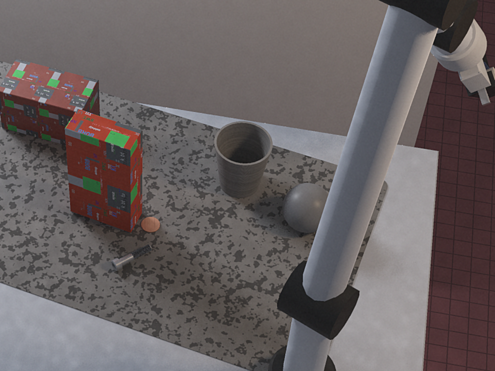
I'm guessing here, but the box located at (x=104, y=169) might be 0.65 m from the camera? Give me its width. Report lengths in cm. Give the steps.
Depth ≈ 152.4 cm
Endpoints: (67, 170), (142, 170)
Size in pixels = 142 − 67 = 75 px
Focal length ≈ 1180 px
Real size = depth × size in pixels / focal length = 152.4 × 75 / 1180 = 9.7 cm
